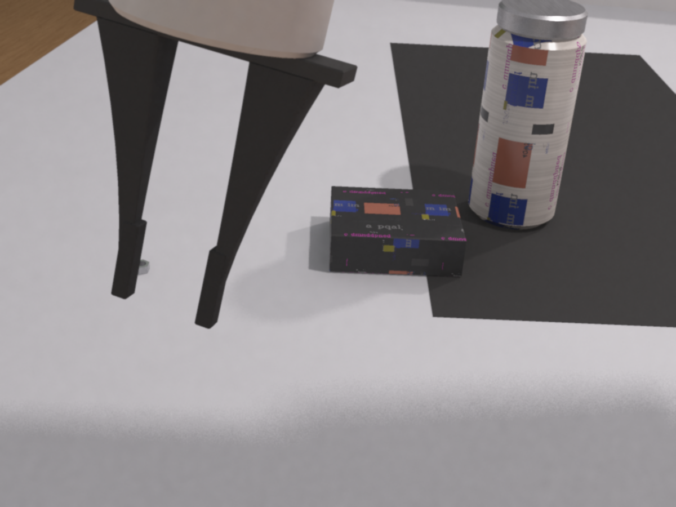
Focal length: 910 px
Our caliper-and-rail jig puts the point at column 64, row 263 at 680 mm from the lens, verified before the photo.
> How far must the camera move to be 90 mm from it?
590 mm
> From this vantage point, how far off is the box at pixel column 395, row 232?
679 mm
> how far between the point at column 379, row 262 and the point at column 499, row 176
132 mm
